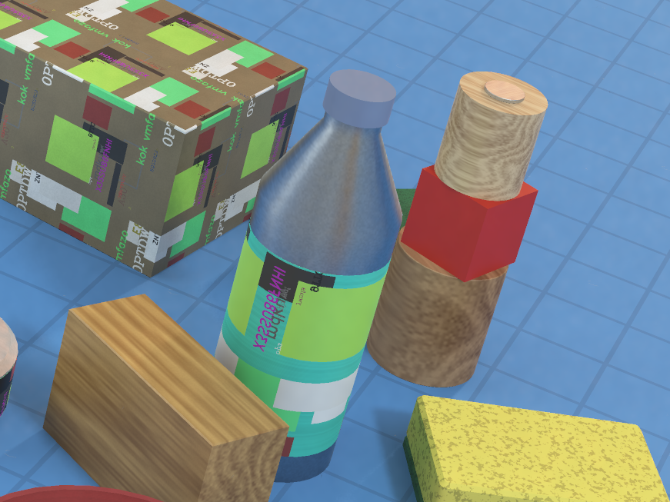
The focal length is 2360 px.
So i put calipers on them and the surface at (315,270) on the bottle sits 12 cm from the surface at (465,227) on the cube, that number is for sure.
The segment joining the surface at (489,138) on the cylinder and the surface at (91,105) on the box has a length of 18 cm.
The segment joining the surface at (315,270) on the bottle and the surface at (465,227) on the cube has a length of 12 cm.
